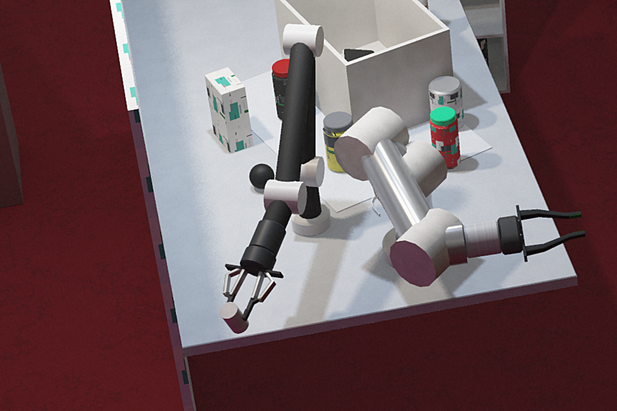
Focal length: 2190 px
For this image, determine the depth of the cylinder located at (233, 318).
Approx. 4.23 m.
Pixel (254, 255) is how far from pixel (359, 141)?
Approx. 0.35 m.
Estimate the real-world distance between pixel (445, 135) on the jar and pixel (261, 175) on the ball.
Approx. 0.41 m.
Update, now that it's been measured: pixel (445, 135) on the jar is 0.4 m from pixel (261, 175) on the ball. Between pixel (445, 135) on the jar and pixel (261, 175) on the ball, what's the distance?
0.4 m.
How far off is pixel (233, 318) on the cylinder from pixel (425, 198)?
Approx. 0.44 m.
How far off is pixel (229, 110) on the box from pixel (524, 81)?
Approx. 1.9 m.
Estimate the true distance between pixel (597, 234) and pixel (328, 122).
Approx. 1.41 m.
